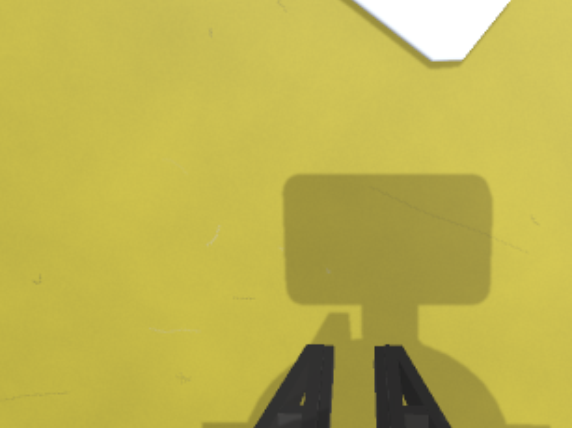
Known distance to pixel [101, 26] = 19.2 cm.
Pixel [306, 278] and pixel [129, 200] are 5.4 cm apart.
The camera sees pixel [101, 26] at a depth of 19.2 cm.
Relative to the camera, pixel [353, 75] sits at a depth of 18.9 cm.
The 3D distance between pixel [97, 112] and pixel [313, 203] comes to 6.3 cm.
